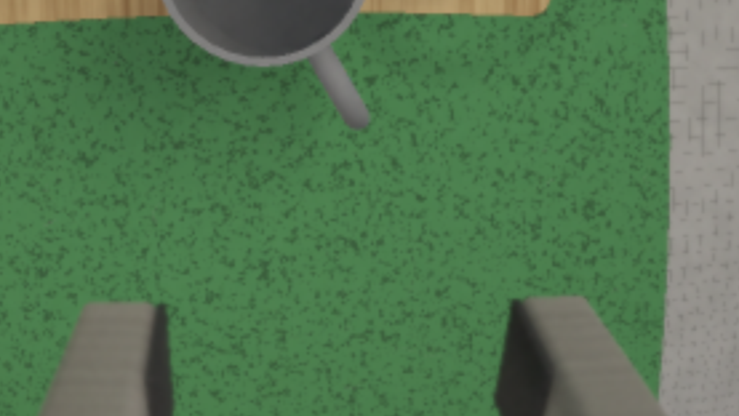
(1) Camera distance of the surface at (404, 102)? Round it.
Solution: Relative to the camera, the surface at (404, 102) sits at a depth of 0.38 m.
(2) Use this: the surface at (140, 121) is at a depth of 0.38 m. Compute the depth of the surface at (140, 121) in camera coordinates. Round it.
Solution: Seen from the camera, the surface at (140, 121) lies at a depth of 0.38 m.
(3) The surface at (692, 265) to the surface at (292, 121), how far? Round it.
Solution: The straight-line distance between the surface at (692, 265) and the surface at (292, 121) is 0.98 m.
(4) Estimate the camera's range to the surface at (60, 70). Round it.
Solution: The distance from the camera to the surface at (60, 70) is 0.37 m.
